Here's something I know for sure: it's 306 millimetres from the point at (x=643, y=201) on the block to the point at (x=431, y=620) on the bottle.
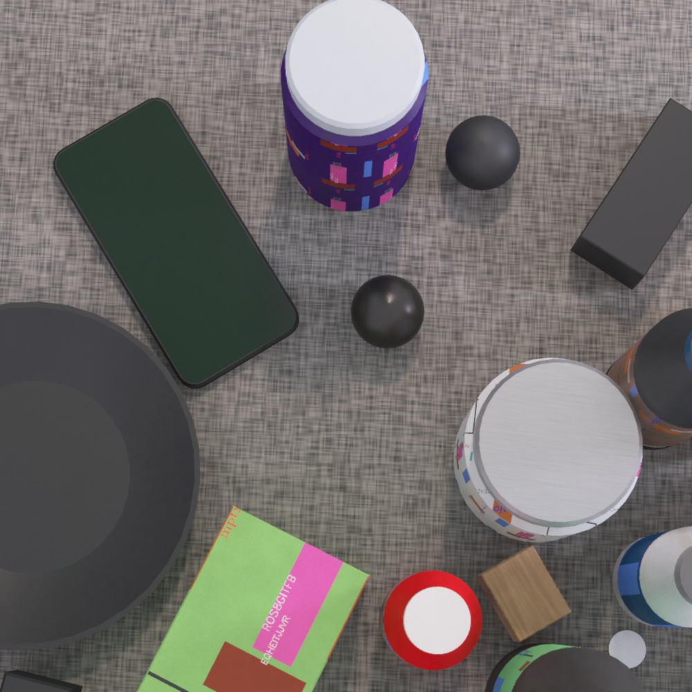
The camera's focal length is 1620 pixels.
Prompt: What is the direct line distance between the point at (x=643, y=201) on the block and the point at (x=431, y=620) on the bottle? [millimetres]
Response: 306 millimetres

